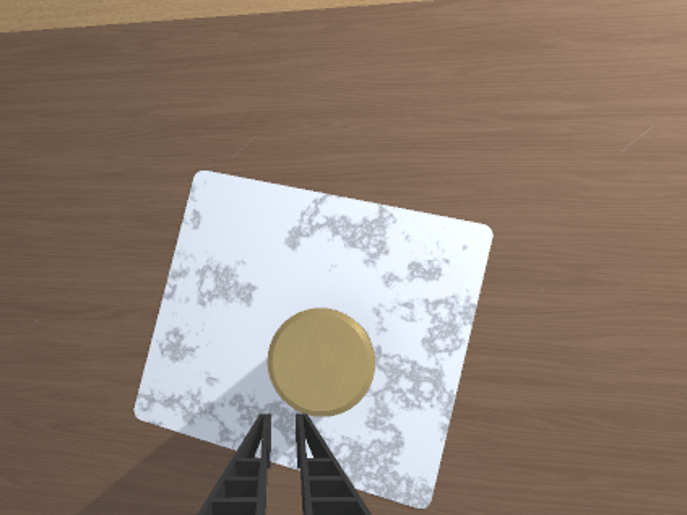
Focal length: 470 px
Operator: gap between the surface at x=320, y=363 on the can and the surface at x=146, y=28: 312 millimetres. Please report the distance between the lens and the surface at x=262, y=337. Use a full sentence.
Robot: The depth of the surface at x=262, y=337 is 329 millimetres.
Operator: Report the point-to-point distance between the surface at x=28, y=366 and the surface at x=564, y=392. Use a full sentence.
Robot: Going straight from the surface at x=28, y=366 to the surface at x=564, y=392 covers 385 millimetres.
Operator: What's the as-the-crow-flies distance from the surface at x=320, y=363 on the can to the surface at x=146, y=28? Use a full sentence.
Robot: Measured point to point, the surface at x=320, y=363 on the can and the surface at x=146, y=28 are 312 millimetres apart.
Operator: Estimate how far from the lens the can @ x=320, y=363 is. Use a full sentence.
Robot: The distance from the camera to the can @ x=320, y=363 is 228 millimetres.
